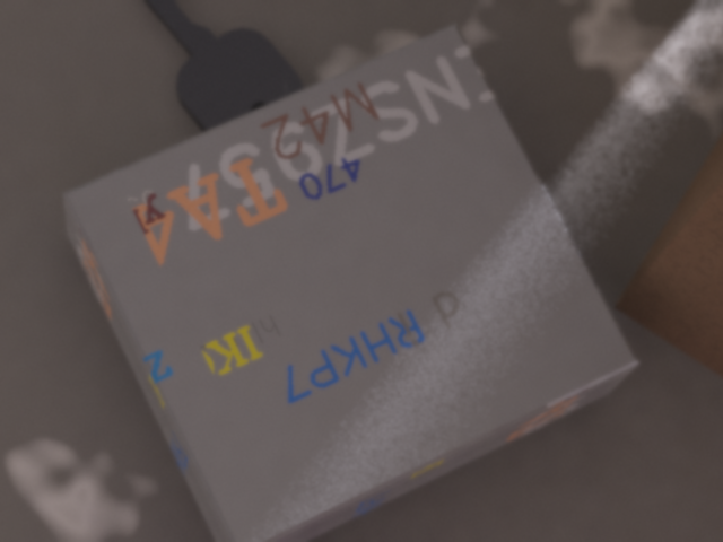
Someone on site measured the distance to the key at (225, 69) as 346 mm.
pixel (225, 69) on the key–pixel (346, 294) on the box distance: 53 mm
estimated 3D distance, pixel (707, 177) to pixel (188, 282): 83 mm
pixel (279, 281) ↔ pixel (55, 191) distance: 48 mm
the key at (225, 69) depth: 346 mm
